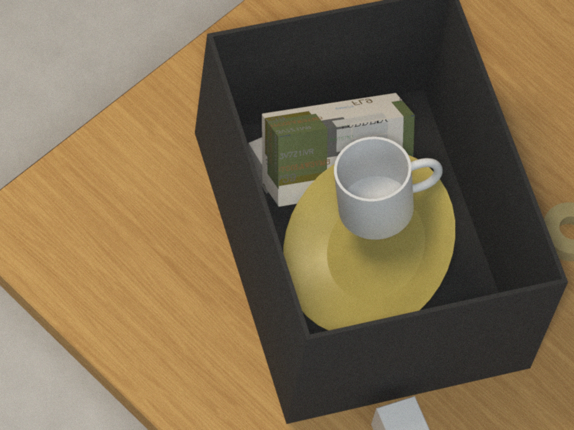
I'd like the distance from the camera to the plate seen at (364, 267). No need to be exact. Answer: 2.7 m
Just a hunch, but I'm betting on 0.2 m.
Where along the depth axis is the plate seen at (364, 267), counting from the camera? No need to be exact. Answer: 2.7 m
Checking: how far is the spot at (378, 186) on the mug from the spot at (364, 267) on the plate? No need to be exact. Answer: 0.1 m
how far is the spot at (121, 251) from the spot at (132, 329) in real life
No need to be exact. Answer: 0.1 m
